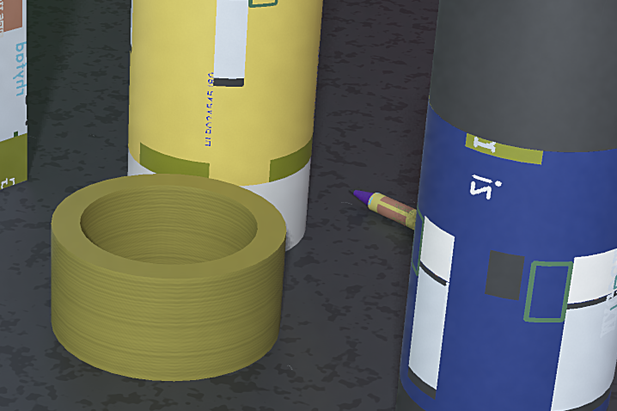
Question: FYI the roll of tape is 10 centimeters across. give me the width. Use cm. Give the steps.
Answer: Physical span ≈ 10.0 cm (given)
No estimate is needed, so the answer is 10.0 cm.
